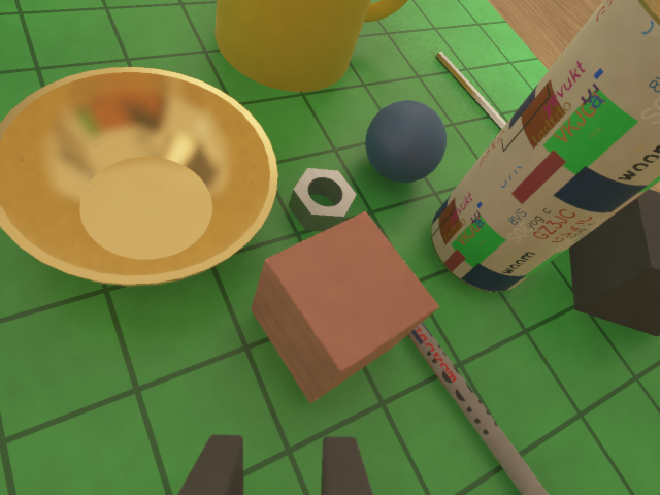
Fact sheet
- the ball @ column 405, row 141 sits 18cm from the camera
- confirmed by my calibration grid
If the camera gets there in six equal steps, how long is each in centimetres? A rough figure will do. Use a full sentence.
That would be 3cm.
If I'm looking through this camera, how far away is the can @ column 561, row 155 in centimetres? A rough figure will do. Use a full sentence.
The can @ column 561, row 155 has a depth from the camera of 13cm.
